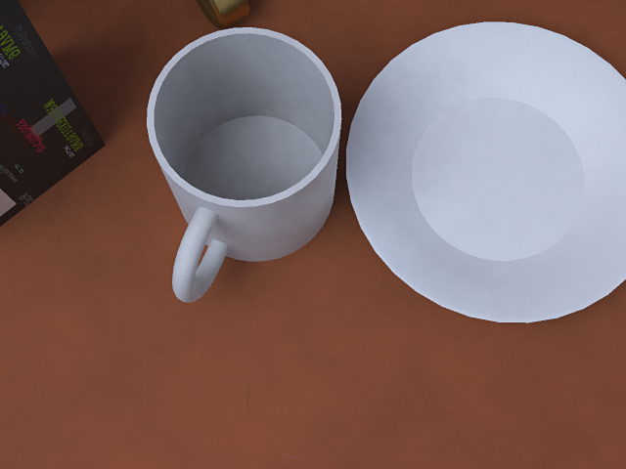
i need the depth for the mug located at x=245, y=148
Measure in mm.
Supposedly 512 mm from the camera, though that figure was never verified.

459

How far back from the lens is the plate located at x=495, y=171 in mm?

456

